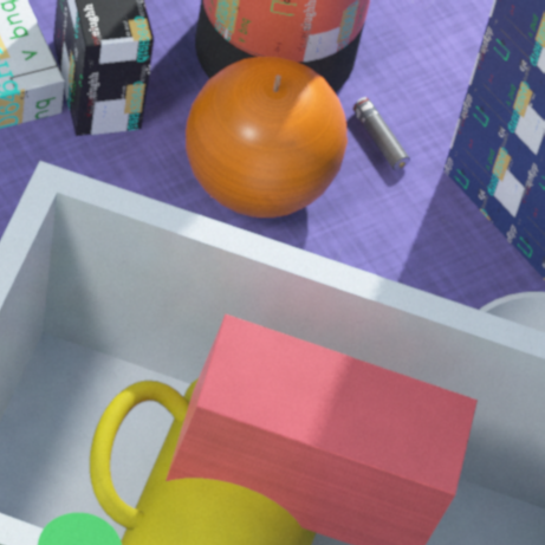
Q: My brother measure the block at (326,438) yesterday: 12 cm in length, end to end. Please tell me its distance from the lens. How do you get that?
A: Physical span = 12.0 cm, as given
Edge pixels: (191, 395), (456, 486)
Span in pixels = √((456 - 191)² + (486 - 395)²) = 280 px
Focal length ≈ 2710 px
Depth = focal length × physical span / span in pixels = 2710 × 12.0 / 280 = 116.1 cm
